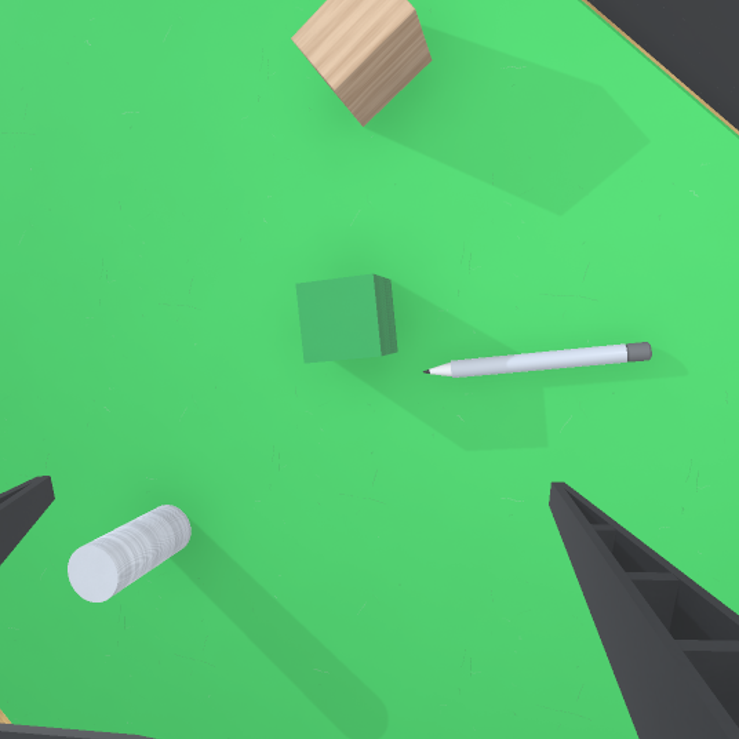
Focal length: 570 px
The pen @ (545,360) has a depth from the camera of 11 inches.
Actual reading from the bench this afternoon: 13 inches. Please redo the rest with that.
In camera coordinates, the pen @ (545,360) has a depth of 13 inches.
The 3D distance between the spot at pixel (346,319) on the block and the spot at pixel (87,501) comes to 10 inches.
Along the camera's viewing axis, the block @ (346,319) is 13 inches out.
